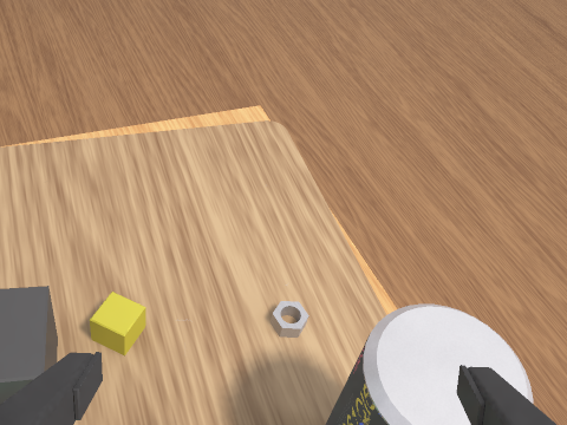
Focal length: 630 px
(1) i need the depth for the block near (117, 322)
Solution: about 33.8 centimeters
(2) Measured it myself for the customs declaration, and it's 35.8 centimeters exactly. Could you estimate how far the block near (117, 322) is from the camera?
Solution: 35.8 centimeters
